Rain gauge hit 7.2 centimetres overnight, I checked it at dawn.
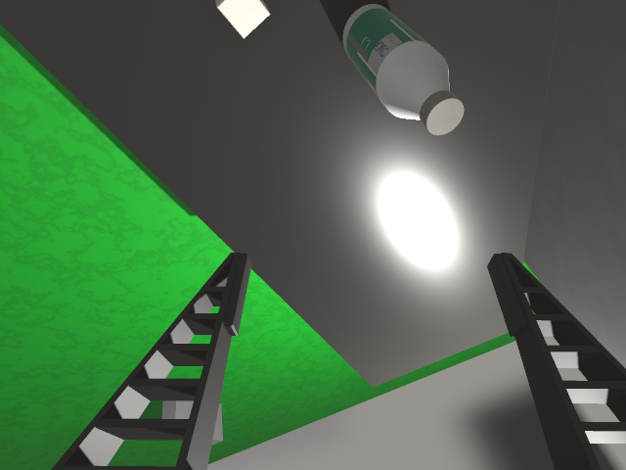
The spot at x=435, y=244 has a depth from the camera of 68.8 centimetres.
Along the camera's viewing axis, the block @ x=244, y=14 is 31.4 centimetres out.
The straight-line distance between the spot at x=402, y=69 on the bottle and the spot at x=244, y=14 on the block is 15.1 centimetres.
